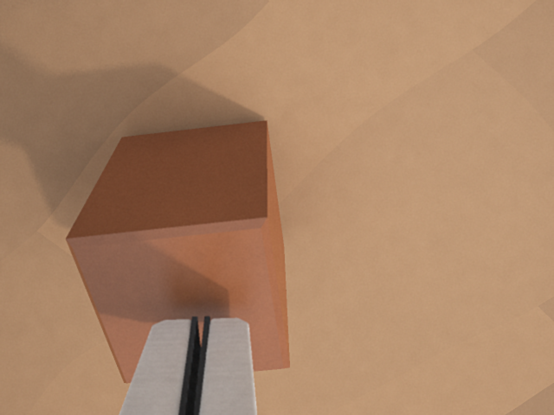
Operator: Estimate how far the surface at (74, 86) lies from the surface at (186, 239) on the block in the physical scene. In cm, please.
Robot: 5.1 cm
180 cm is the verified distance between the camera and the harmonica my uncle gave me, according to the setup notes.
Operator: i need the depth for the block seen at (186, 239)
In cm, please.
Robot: 8.4 cm
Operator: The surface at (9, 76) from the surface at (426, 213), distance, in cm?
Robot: 10 cm
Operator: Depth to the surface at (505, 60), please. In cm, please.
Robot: 11.1 cm
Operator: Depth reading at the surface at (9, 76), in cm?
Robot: 11.1 cm
